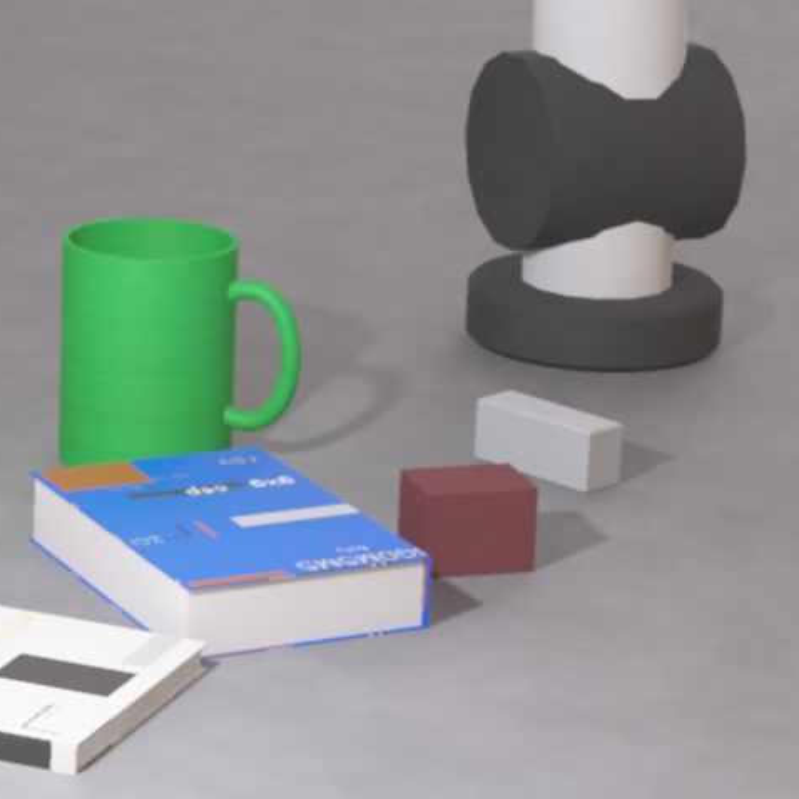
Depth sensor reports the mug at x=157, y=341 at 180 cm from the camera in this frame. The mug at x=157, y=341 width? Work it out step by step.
Distance from the camera ≈ 180.0 cm (your figure)
Edges: (61, 342), (300, 342)
Apparent span = 300 - 61 = 239 px
Focal length ≈ 3700 px
Physical span = distance from the camera · apparent span / focal length = 180.0 · 239 / 3700 = 11.6 cm
